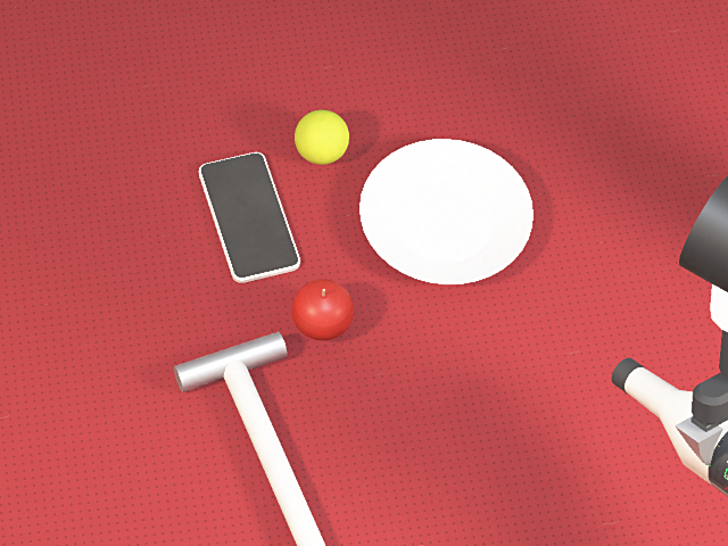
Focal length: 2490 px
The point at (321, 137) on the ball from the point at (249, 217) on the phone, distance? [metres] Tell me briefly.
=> It's about 0.11 meters.
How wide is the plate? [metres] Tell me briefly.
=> Looks like 0.18 meters.
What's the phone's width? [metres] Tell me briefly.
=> 0.07 meters or so.
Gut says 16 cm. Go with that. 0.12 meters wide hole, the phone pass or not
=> yep
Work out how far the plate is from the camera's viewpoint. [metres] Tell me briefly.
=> About 2.57 meters from the camera.
